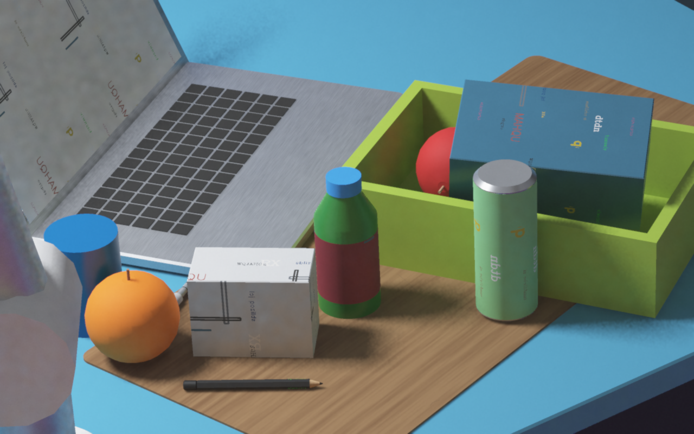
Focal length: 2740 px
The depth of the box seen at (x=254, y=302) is 7.4 feet.
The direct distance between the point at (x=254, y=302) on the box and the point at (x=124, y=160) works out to 1.1 feet.
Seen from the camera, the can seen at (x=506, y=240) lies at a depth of 7.5 feet.
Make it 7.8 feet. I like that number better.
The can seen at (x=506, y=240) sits 7.5 feet from the camera.
